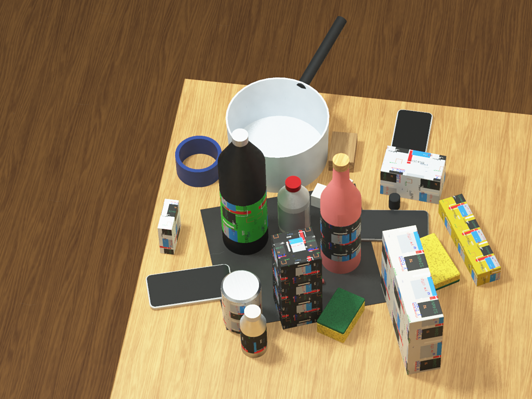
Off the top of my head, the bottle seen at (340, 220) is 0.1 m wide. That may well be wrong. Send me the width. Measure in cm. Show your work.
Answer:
Distance ≈ 411.1 cm
Edges: (320, 213), (361, 213)
Span in the image = 361 - 320 = 41 px
Focal length ≈ 2240 px
True span = distance × span in the image / focal length = 411.1 × 41 / 2240 = 7.5 cm
